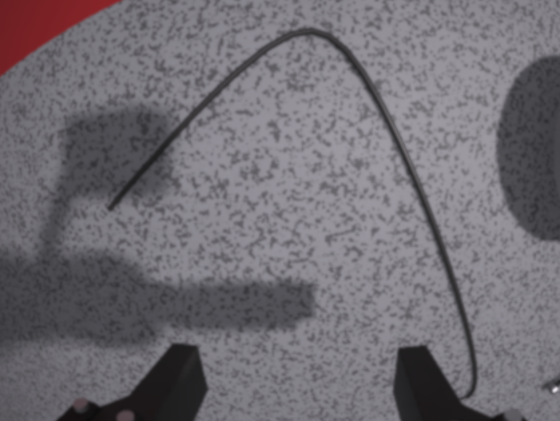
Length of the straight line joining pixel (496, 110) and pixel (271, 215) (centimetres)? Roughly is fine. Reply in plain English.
Roughly 12 centimetres.
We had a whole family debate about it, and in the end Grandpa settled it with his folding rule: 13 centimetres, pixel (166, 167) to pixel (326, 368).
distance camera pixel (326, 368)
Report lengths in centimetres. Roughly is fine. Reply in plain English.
16 centimetres.
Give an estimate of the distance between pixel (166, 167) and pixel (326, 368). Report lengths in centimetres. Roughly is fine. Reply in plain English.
It comes to 13 centimetres.
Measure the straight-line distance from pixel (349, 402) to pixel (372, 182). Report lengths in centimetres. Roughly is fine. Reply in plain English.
Straight line: 13 centimetres.
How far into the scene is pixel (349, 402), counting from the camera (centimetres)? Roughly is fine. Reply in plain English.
The camera is 17 centimetres from pixel (349, 402).
